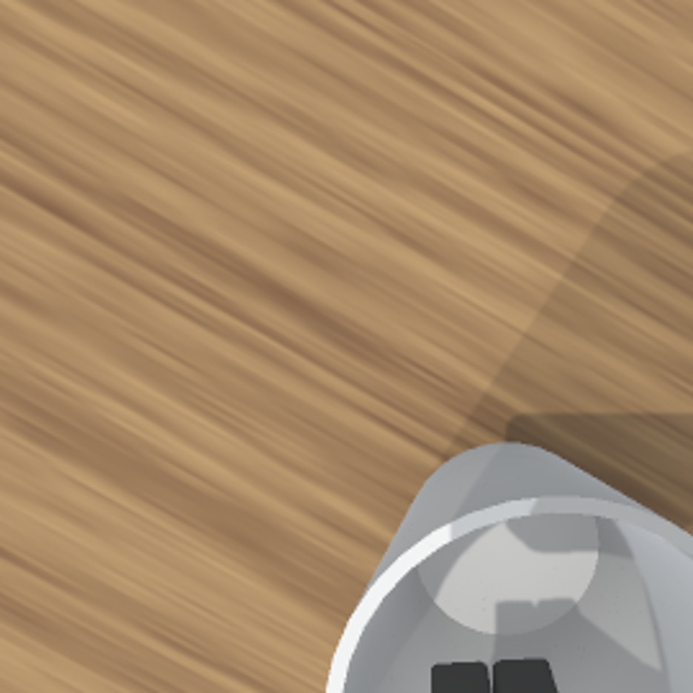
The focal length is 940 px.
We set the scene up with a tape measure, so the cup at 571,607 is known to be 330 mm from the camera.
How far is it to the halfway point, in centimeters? Going by the figure you gave, it's 16.5 cm.
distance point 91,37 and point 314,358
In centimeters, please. It comes to 13.1 cm.
